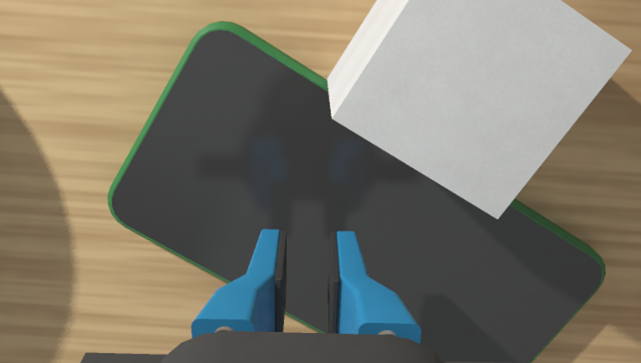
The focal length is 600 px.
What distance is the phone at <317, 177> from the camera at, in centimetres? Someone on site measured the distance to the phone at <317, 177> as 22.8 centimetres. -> The camera is 22.8 centimetres from the phone at <317, 177>.
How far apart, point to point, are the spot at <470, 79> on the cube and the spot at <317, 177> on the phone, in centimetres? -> I get 8 centimetres.
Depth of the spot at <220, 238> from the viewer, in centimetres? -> 23.7 centimetres.
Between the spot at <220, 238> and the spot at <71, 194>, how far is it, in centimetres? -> I get 6.3 centimetres.
